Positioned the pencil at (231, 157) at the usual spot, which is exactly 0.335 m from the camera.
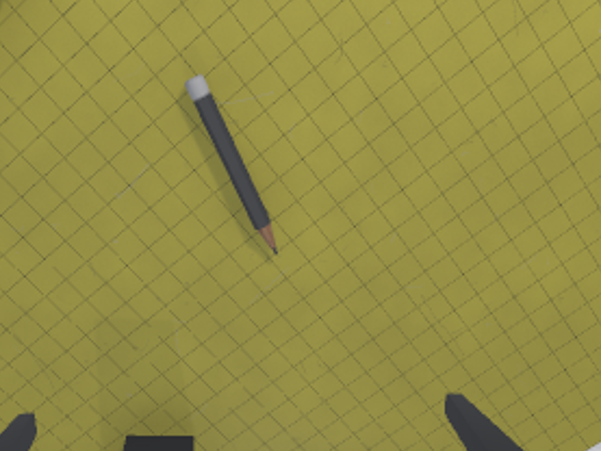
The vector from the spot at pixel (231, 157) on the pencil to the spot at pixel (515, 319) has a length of 0.191 m.
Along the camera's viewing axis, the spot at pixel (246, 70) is 0.334 m out.
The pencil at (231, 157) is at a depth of 0.335 m.
